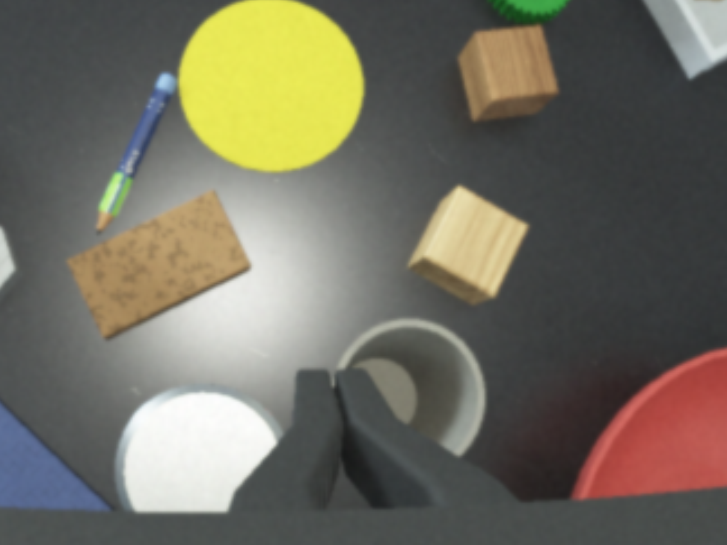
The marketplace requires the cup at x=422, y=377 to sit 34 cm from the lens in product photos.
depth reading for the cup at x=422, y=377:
46 cm
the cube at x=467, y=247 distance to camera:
45 cm
